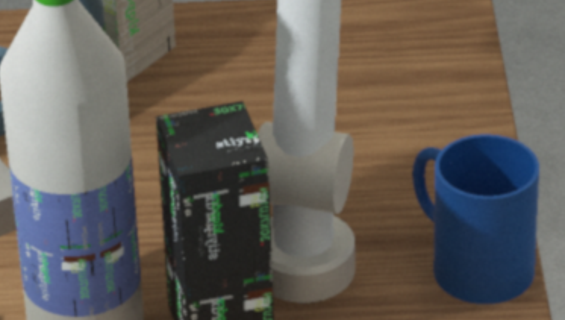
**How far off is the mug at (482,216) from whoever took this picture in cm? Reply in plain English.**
In camera coordinates, the mug at (482,216) has a depth of 198 cm.

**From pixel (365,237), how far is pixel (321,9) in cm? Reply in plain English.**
Measured in 3D, the distance from pixel (365,237) to pixel (321,9) is 24 cm.

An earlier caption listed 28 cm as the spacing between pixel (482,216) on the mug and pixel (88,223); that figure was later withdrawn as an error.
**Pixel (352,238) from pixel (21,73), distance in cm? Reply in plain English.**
In the real scene, pixel (352,238) and pixel (21,73) are separated by 32 cm, point to point.

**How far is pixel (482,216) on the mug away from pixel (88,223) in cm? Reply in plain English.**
Straight-line distance, pixel (482,216) on the mug to pixel (88,223): 29 cm.

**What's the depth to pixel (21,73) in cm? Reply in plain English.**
Measured from the camera, pixel (21,73) is 186 cm away.

